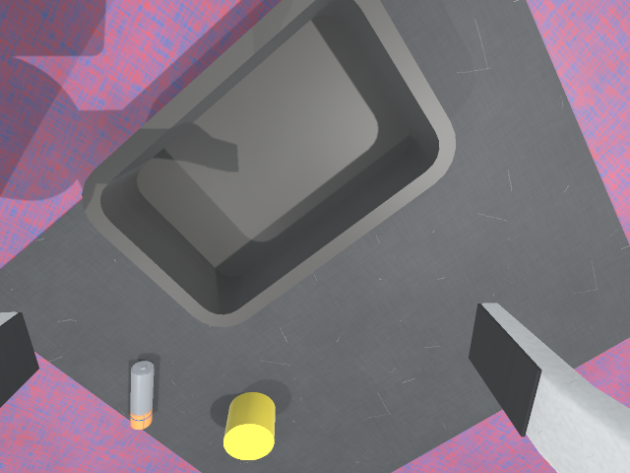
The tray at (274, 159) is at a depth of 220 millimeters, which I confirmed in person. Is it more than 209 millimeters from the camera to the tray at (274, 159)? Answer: Yes.
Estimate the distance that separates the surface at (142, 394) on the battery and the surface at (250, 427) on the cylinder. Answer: ~83 millimeters.
